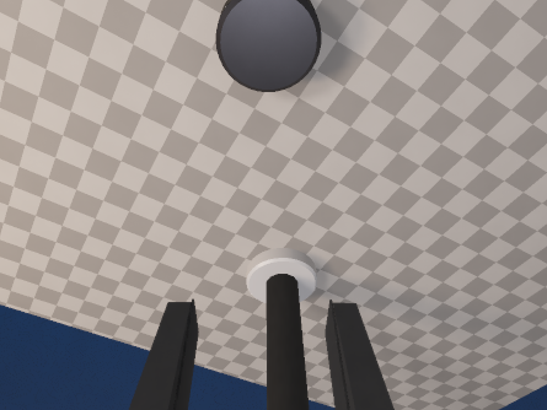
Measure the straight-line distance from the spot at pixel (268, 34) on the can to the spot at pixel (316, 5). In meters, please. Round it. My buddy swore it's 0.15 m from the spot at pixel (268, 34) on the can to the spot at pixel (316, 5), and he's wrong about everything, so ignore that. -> Straight line: 0.05 m.
